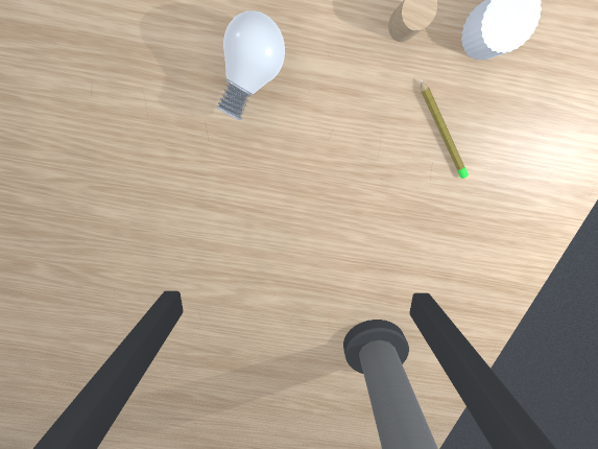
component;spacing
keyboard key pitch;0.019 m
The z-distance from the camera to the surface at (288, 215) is 0.32 m.
